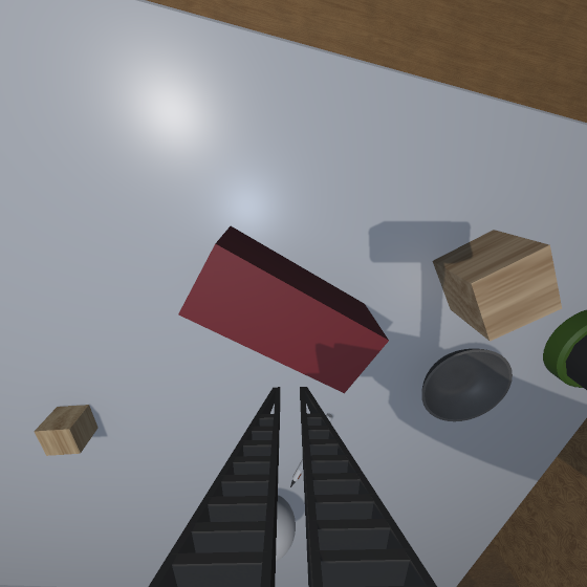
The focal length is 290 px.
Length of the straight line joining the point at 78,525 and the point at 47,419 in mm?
211
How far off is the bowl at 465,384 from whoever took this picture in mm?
322
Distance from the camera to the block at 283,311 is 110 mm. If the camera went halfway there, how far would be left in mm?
55
